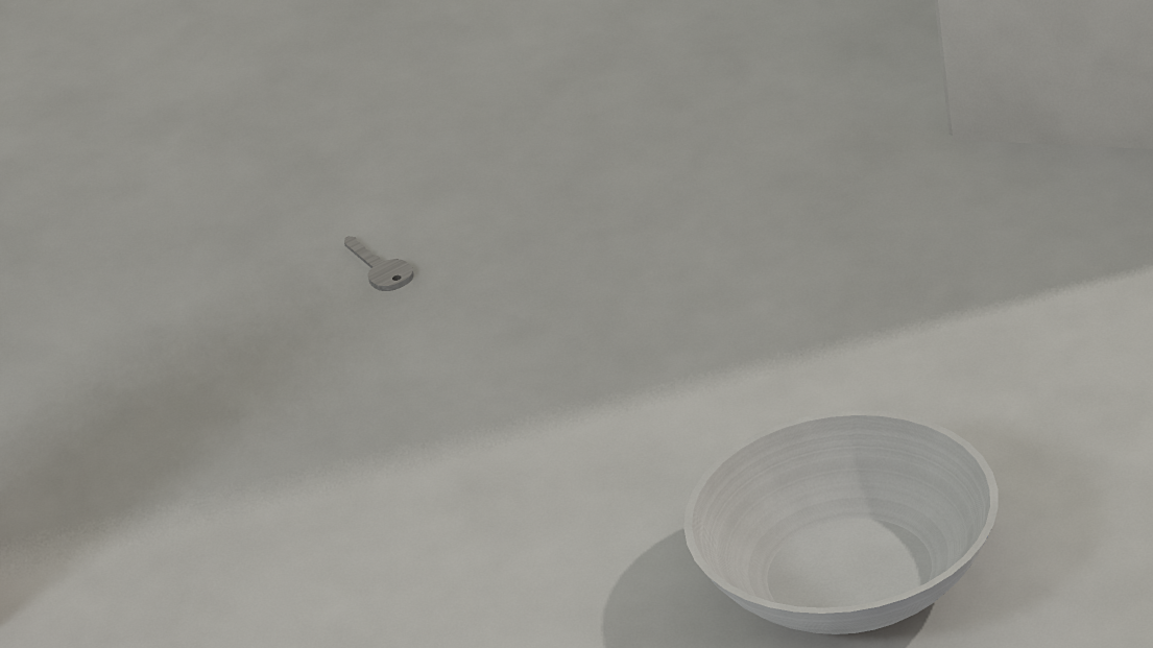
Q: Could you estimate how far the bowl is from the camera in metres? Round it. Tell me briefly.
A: The bowl sits about 1.4 metres away.
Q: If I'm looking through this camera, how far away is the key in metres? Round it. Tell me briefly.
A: 1.5 metres or so.
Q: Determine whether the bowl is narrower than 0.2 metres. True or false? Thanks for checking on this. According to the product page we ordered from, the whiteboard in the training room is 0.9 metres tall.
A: true
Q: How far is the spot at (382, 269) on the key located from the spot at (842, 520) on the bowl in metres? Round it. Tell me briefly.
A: Close to 0.3 metres.
